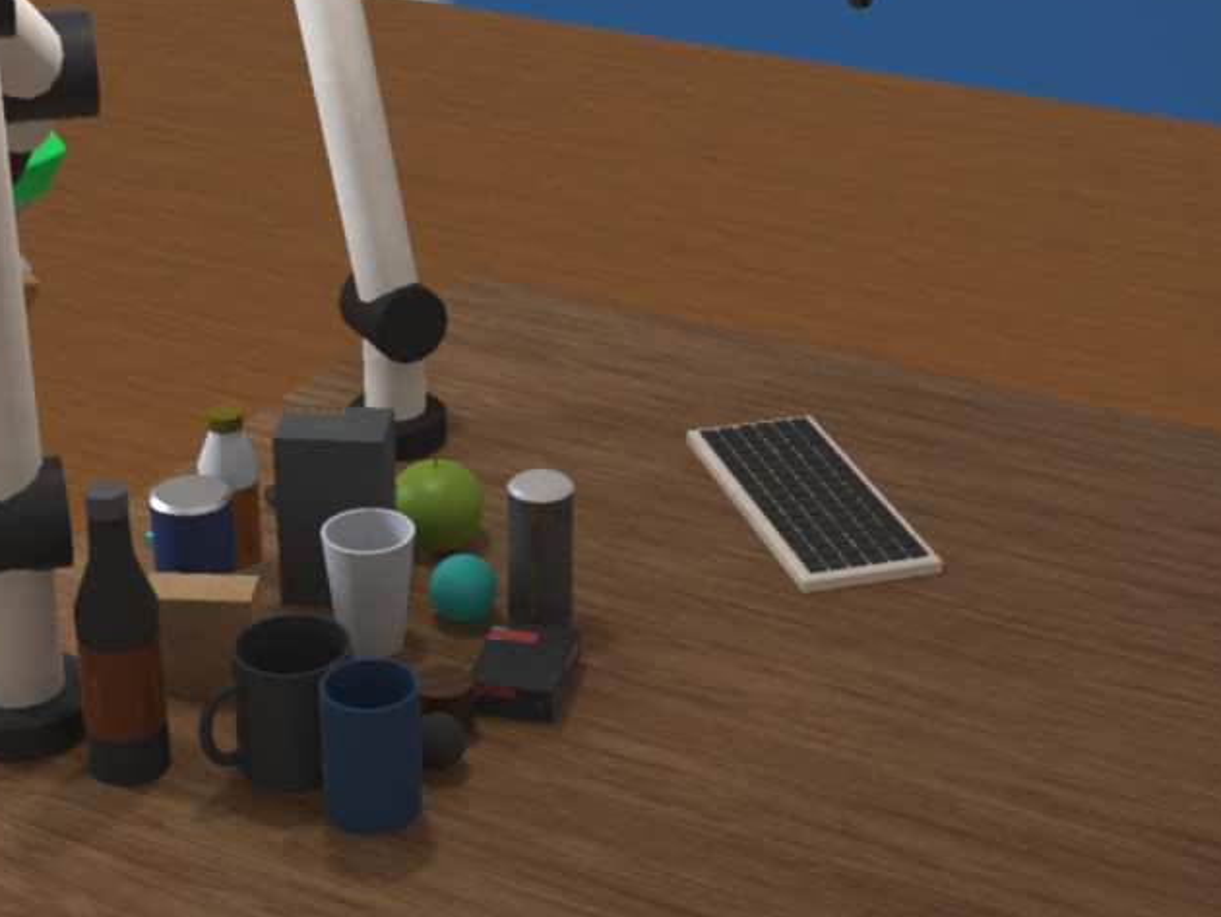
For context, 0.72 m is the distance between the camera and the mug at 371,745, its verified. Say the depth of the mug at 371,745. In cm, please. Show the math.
Distance from the camera = 72.0 cm (given)
There's nothing to calculate: the depth is 72.0 cm.
